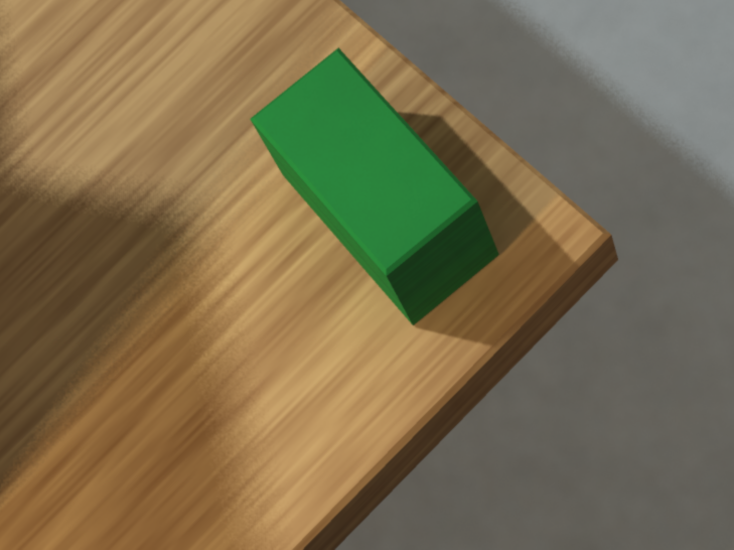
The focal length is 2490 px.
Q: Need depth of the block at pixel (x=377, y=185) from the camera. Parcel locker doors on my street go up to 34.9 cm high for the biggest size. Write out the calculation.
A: Physical span ≈ 9.0 cm
Edges: (291, 85), (462, 283)
Span in pixels = √((462 − 291)² + (283 − 85)²) = 262 px
Distance = focal length × physical span ÷ span in pixels = 2490 × 9.0 ÷ 262 = 85.5 cm
